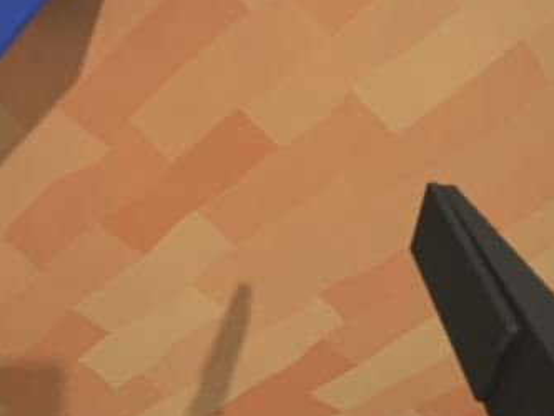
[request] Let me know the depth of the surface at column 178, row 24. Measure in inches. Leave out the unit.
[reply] 6.5
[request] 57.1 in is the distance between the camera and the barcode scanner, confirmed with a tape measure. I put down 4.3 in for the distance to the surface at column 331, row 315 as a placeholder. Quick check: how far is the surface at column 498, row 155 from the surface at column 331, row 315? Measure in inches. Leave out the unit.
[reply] 3.5
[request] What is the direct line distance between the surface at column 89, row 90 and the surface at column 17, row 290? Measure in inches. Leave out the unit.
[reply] 3.6
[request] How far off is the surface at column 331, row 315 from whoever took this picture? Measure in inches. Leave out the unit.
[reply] 9.6
